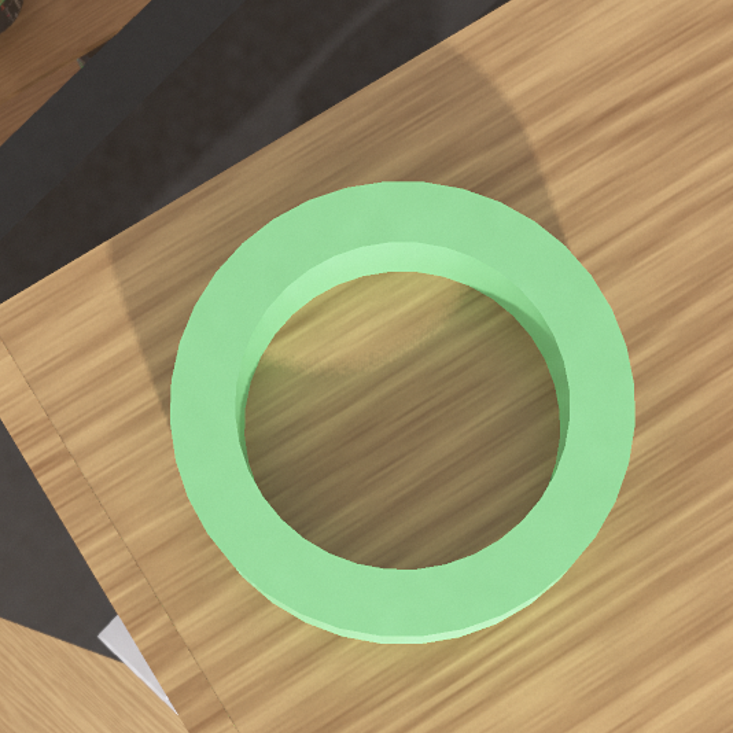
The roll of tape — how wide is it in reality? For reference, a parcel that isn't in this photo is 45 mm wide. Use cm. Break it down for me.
Distance from the camera ~ 38.7 cm
Opposite edges: (228, 258), (574, 561)
Apparent size = sqrt((574 - 228)**2 + (561 - 258)**2) = 460 px
Focal length ~ 1710 px
Actual size = distance from the camera * apparent size / focal length = 38.7 * 460 / 1710 = 10.4 cm
